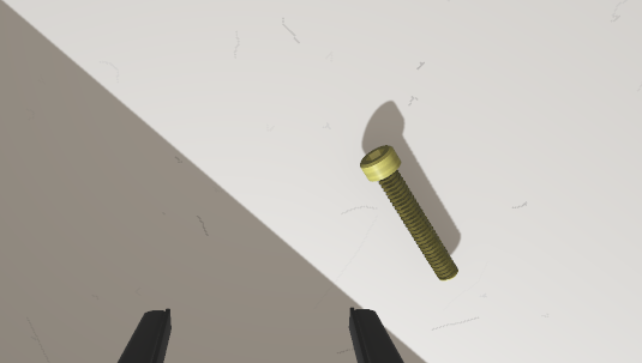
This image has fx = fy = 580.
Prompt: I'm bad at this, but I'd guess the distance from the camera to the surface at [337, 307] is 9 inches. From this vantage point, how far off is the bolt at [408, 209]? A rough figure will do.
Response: About 10 inches.

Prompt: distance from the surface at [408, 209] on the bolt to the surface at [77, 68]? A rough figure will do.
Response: About 6 inches.

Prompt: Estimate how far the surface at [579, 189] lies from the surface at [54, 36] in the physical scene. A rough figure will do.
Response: About 9 inches.

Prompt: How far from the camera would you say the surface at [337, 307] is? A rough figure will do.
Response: About 11 inches.

